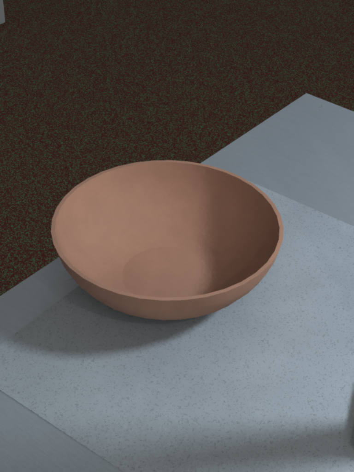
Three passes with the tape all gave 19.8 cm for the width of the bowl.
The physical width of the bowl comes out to 19.8 cm.
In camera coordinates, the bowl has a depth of 89.2 cm.
